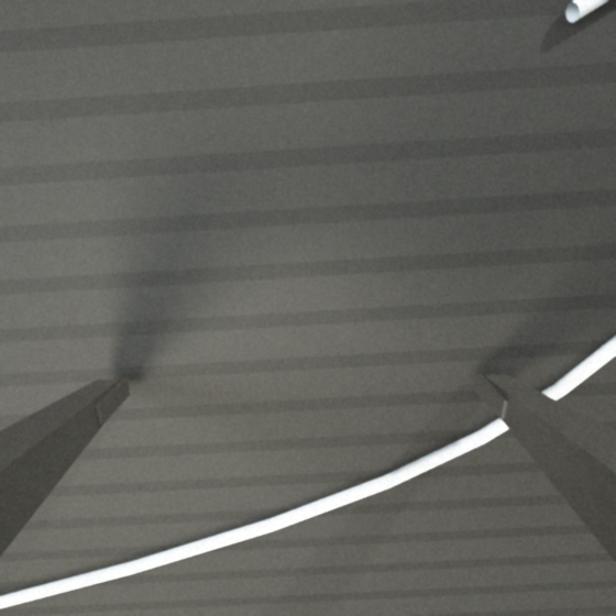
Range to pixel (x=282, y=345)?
Estimated at 98 mm.
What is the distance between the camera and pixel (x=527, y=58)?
Roughly 78 mm.
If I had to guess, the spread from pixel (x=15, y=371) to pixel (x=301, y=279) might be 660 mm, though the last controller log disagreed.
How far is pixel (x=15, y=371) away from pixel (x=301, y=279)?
The distance is about 89 mm.
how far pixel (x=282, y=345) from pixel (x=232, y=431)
Roughly 33 mm in a straight line.
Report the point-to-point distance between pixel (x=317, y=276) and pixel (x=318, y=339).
18 mm
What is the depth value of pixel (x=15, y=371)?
Looks like 100 mm.
